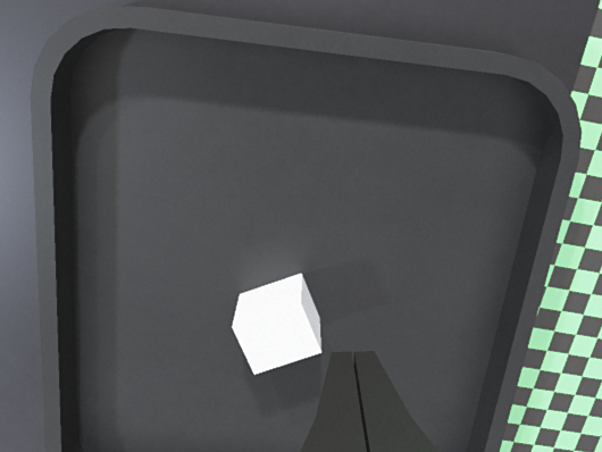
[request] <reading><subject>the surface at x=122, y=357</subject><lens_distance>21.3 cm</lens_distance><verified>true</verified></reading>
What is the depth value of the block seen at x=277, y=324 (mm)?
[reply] 183 mm
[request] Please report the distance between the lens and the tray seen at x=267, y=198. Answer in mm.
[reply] 192 mm
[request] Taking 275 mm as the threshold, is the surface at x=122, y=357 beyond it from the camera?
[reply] No
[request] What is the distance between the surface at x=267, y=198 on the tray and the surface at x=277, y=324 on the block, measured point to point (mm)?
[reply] 41 mm
